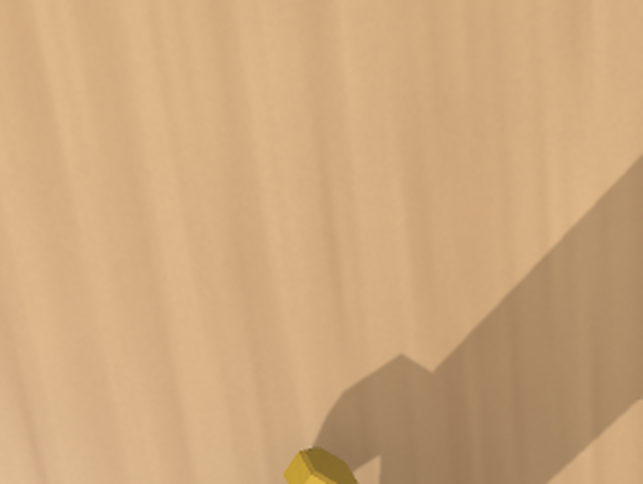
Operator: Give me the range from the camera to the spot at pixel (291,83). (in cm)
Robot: 10.5
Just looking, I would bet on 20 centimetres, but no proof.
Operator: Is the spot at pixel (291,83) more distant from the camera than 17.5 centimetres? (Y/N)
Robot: N
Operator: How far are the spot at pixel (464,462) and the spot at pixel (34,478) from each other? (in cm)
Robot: 5.7
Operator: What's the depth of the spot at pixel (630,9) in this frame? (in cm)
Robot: 10
